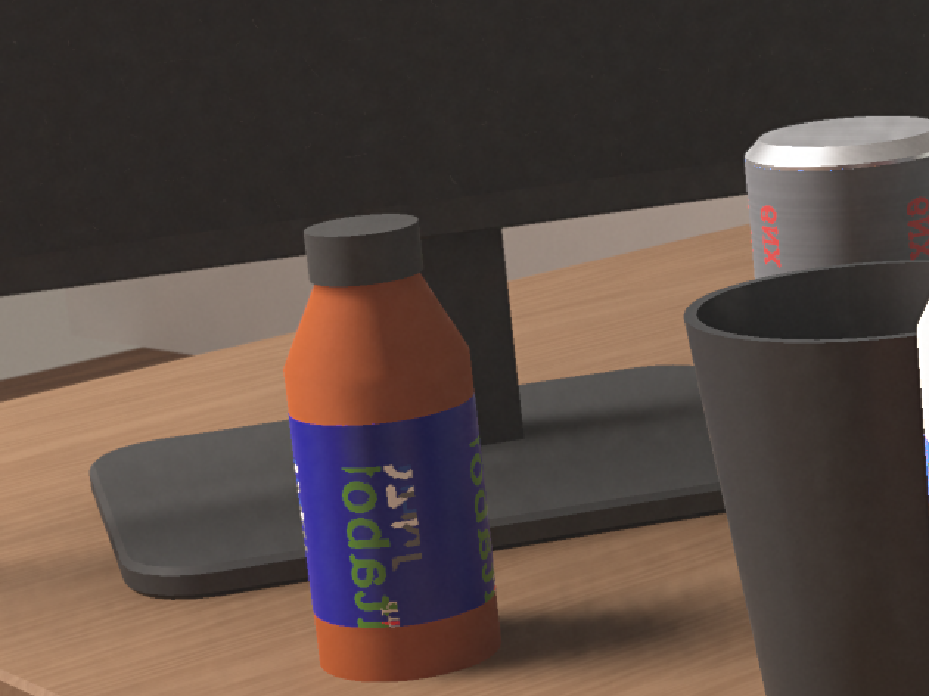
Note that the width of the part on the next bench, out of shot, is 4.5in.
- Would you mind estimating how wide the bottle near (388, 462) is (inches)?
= 1.9
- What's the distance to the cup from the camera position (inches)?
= 26.1
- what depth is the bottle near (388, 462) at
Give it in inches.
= 30.4
